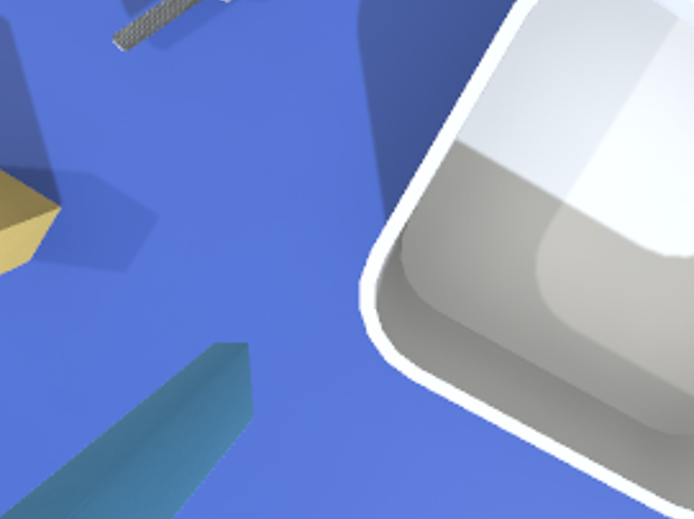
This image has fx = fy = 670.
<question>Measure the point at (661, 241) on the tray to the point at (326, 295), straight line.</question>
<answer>It's about 11.1 cm.</answer>
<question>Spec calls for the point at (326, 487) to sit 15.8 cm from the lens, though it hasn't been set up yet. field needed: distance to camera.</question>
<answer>It's 25.9 cm away.</answer>
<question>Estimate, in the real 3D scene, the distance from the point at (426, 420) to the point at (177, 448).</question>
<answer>About 14.9 cm, straight-line.</answer>
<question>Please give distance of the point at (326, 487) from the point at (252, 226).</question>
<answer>Looks like 9.6 cm.</answer>
